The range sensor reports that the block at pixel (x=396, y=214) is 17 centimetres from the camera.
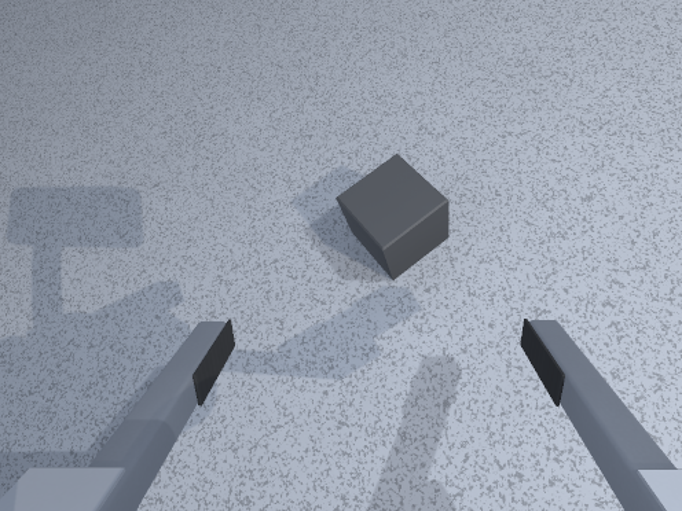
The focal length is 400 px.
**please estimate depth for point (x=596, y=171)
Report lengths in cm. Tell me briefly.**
Measured from the camera, point (x=596, y=171) is 19.4 cm away.

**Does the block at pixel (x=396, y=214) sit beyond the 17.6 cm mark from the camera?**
No

